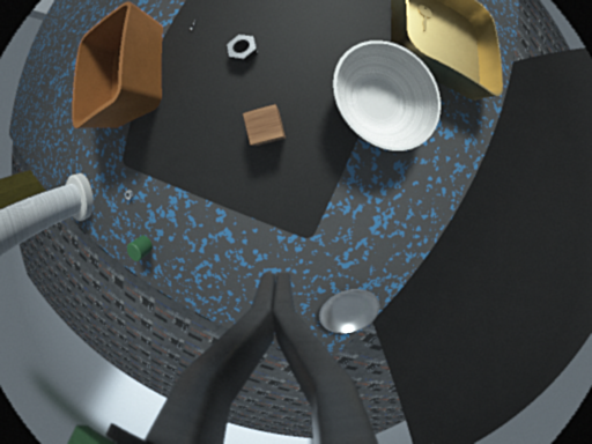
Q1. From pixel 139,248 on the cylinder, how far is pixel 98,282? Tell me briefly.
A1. Just about 229.1 centimeters.

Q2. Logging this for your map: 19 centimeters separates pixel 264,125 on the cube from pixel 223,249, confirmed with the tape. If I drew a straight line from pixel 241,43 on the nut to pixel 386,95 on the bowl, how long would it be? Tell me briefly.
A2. I get 20.6 centimeters.

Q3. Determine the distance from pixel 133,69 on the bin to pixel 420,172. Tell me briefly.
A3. Straight line: 41.6 centimeters.

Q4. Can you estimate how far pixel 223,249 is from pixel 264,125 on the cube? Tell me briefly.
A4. It's 19 centimeters.

